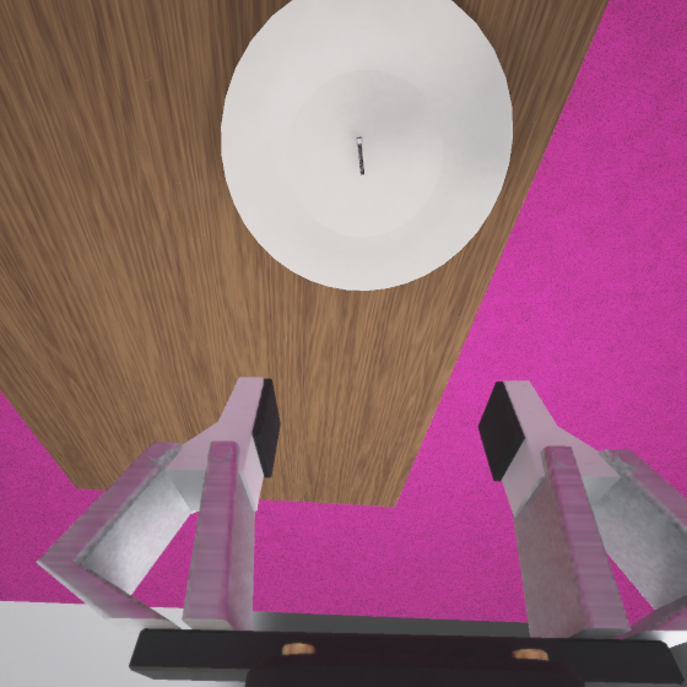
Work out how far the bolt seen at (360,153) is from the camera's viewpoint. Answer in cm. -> 31.8 centimeters
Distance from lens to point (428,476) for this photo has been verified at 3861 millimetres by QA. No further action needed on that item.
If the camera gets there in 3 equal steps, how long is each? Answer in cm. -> 128.7 centimeters
